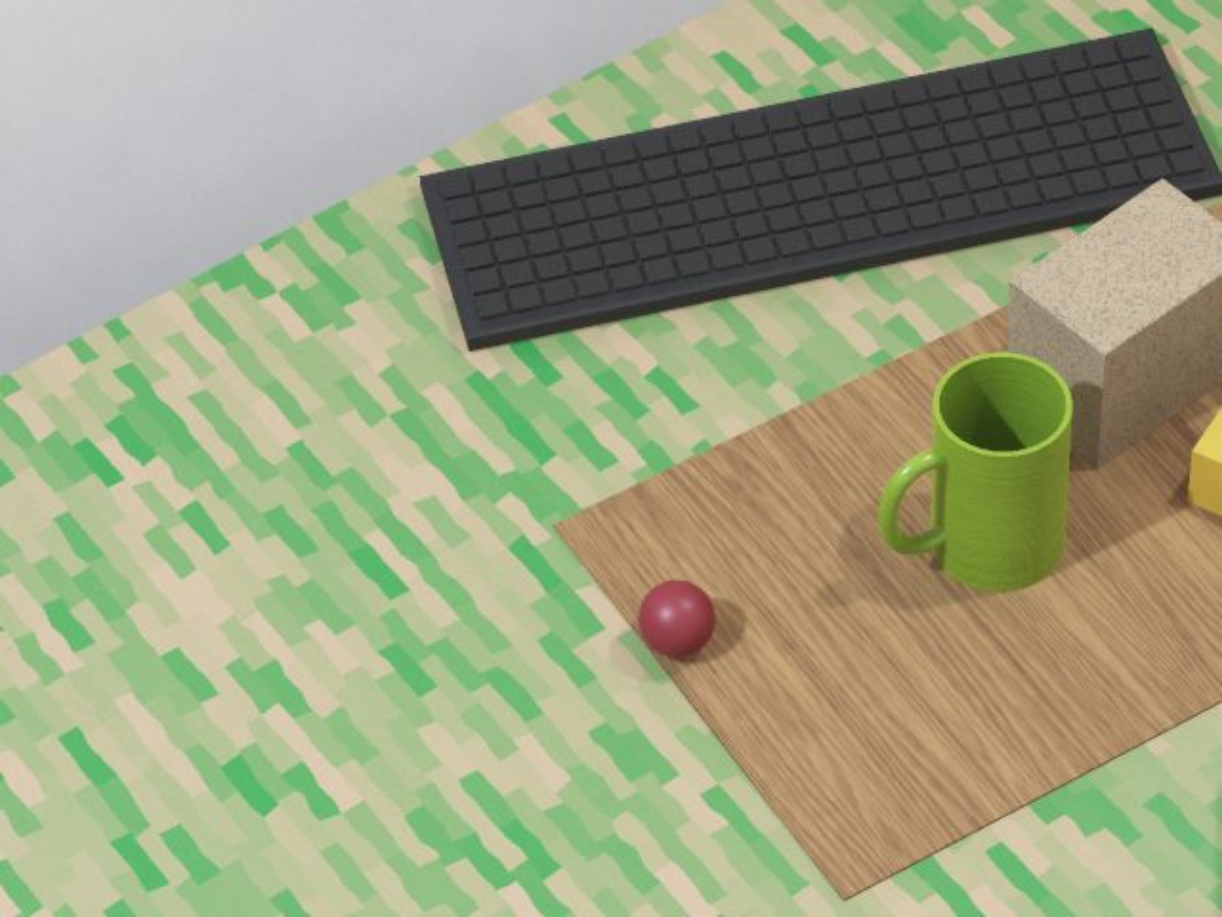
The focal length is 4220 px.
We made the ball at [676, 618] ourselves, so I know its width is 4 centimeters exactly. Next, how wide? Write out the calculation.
Physical span ≈ 4.0 cm (as stated)
Answer: 4.0 cm
